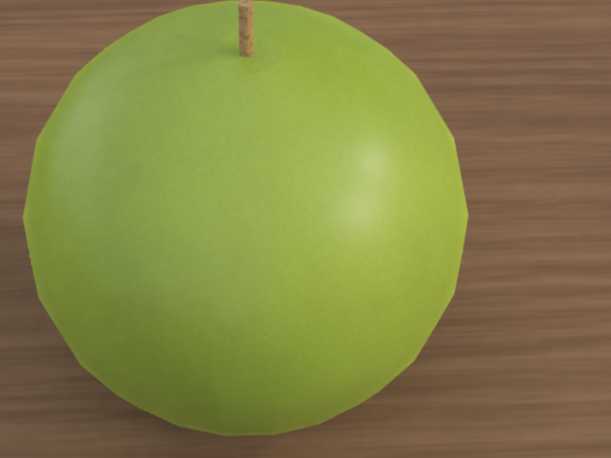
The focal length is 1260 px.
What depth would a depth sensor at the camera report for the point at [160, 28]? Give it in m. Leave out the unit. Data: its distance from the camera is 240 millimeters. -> 0.24
